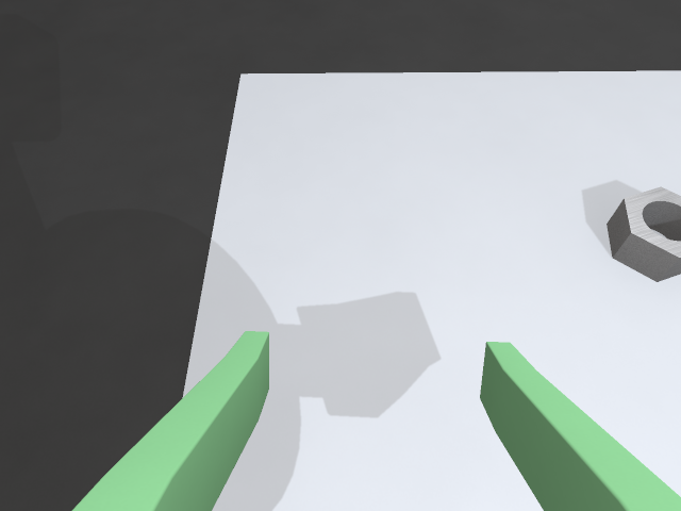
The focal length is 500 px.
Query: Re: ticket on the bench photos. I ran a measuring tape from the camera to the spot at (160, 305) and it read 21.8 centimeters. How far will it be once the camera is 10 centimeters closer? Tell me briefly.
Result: That would be 11.8 centimeters.
